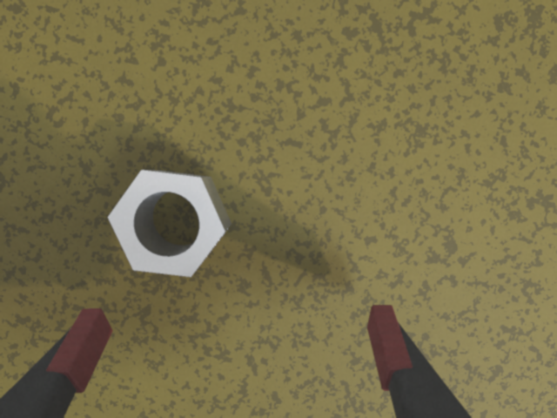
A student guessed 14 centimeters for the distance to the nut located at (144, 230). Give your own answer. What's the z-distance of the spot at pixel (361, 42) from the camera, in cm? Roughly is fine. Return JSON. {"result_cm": 12}
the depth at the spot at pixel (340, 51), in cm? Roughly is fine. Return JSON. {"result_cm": 12}
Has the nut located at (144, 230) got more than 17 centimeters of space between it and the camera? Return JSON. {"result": false}
